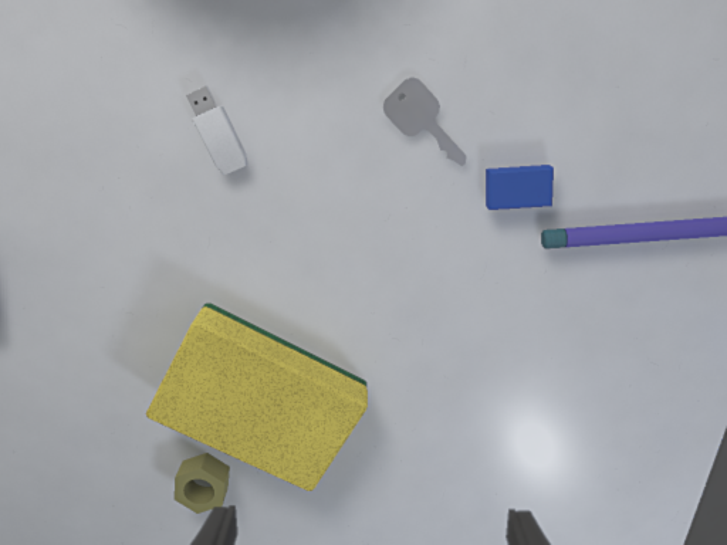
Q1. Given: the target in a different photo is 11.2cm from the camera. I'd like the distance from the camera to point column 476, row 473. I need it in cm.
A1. About 40.2 centimetres.

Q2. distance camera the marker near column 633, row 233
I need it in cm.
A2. About 33.3 centimetres.

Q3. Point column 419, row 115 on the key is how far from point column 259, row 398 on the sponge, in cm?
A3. About 18.6 centimetres.

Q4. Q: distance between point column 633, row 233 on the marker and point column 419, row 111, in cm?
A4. About 13.9 centimetres.

